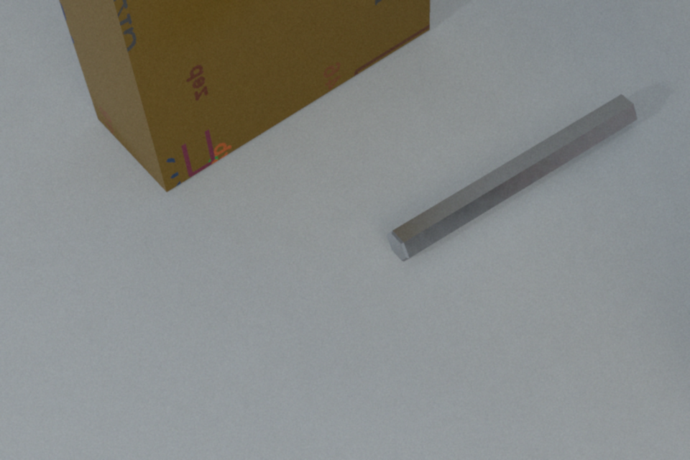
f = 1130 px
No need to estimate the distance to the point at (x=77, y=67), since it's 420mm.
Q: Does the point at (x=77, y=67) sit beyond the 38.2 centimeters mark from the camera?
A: yes
